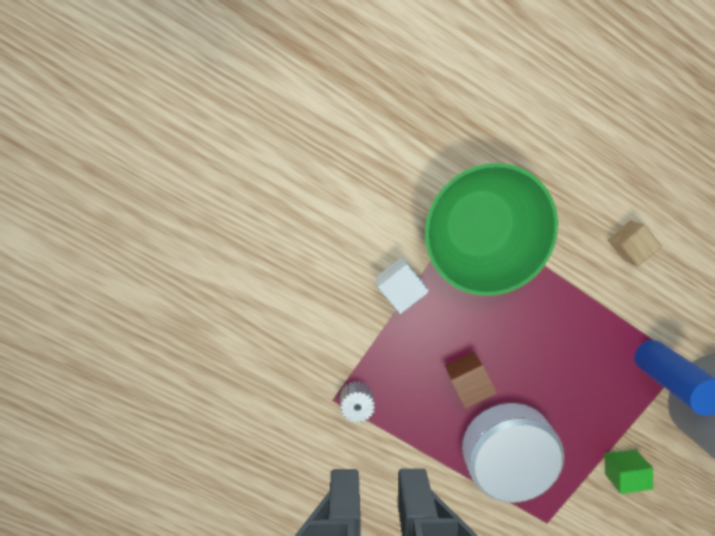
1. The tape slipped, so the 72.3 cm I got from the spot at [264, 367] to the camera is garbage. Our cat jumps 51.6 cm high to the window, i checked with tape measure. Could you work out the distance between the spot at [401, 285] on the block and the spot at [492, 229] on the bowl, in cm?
9.2
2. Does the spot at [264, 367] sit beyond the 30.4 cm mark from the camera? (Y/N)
Y.
